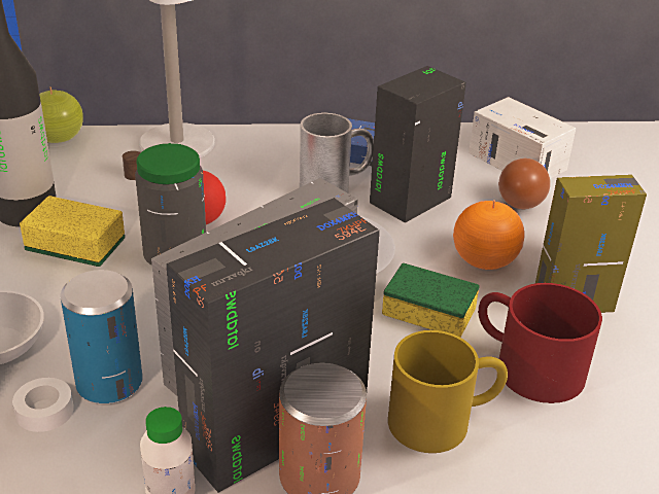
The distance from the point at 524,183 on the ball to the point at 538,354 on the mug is 0.339 m.
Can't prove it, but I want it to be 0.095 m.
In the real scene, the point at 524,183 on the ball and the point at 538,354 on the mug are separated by 0.339 m, point to point.
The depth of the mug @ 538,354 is 0.9 m.
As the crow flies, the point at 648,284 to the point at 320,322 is 0.49 m.
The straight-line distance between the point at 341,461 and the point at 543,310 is 0.31 m.
